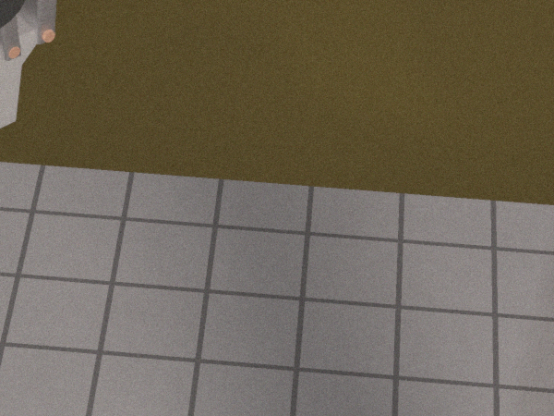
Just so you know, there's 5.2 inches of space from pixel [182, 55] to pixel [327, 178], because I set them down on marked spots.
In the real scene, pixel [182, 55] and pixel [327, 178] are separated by 5.2 inches, point to point.
